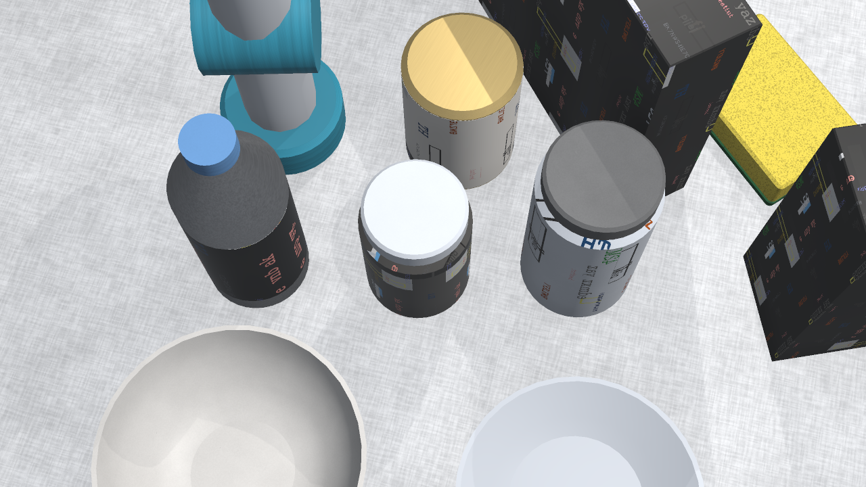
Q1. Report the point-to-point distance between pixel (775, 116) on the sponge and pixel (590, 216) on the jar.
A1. Somewhere around 22 cm.

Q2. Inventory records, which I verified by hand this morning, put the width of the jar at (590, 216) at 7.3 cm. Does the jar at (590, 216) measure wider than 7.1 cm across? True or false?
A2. true

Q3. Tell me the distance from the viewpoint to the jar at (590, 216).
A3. The depth is 63.9 cm.

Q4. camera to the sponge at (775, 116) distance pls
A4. 79.8 cm from the camera.

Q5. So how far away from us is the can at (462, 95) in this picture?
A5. The camera is 71.2 cm from the can at (462, 95).

